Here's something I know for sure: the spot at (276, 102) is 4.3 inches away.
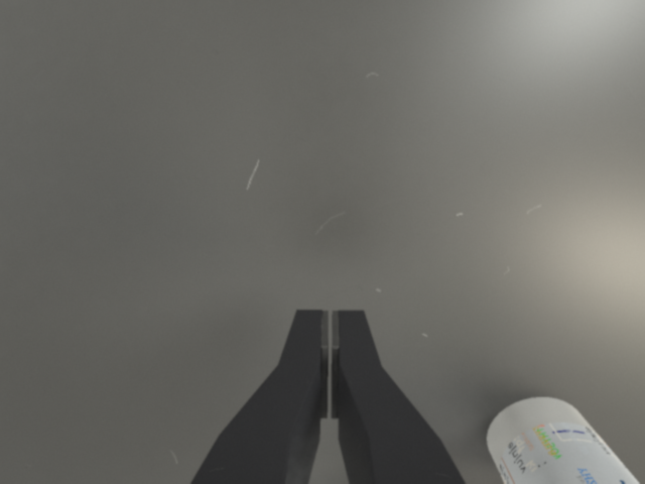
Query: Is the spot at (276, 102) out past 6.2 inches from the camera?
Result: no
